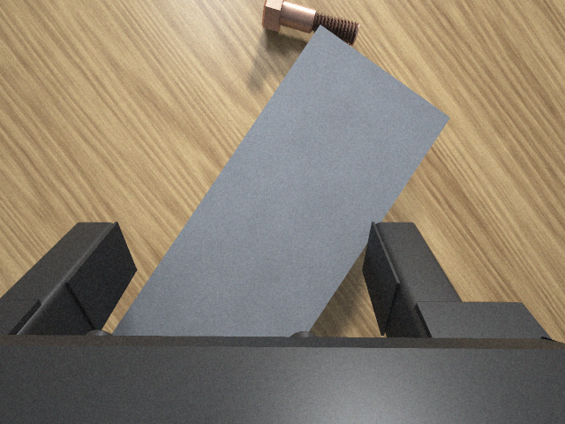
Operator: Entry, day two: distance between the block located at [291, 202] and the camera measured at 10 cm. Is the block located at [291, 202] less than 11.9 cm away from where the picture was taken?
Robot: Yes
